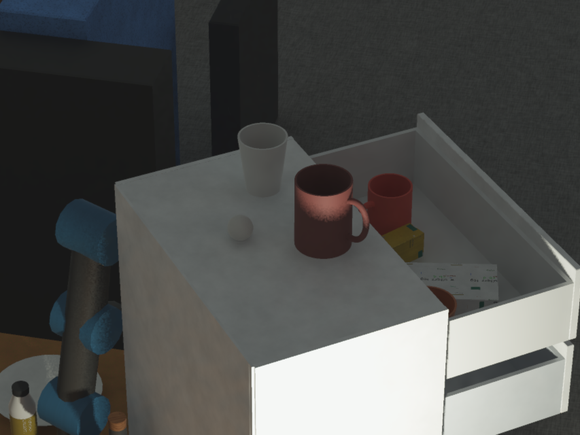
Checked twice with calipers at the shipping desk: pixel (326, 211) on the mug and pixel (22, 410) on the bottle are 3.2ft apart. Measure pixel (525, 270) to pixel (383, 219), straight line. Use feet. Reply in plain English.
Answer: It comes to 1ft.
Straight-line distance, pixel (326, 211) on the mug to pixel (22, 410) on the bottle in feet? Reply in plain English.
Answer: It comes to 3.2ft.
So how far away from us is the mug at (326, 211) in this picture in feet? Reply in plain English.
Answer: Depth: 12.2ft.
